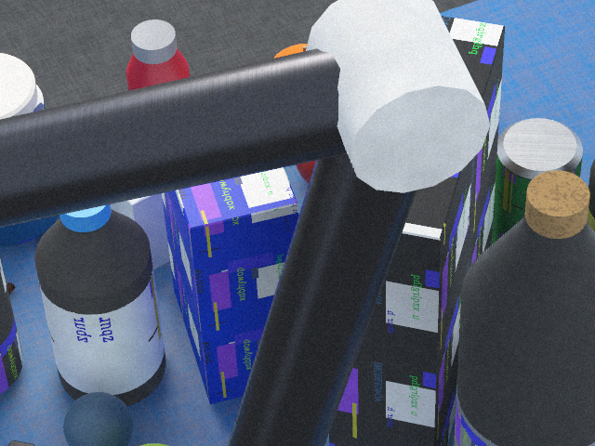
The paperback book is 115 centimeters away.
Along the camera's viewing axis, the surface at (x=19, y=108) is 124 centimeters out.
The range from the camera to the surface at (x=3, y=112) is 123 centimeters.
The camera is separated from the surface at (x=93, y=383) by 121 centimeters.
